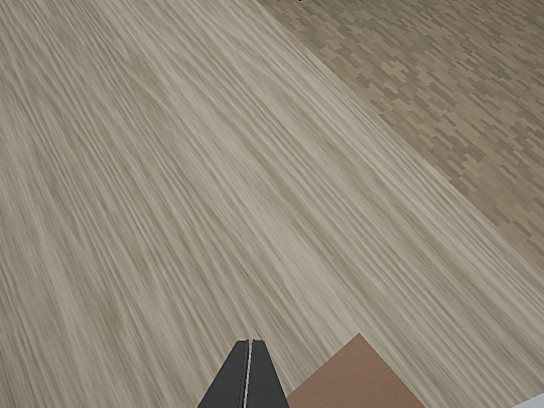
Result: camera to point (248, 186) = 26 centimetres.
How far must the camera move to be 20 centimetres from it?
6 centimetres
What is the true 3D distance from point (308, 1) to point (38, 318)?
approximately 171.1 centimetres
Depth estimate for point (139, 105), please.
approximately 29 centimetres
